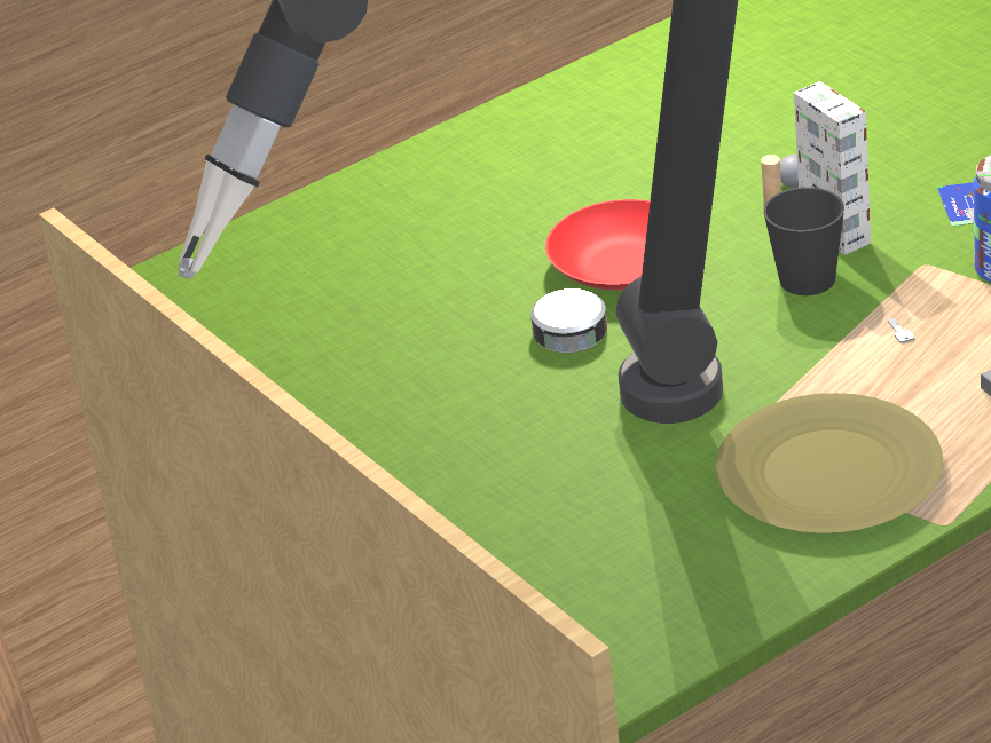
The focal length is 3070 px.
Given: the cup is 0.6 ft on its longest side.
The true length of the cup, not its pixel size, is 0.6 ft.
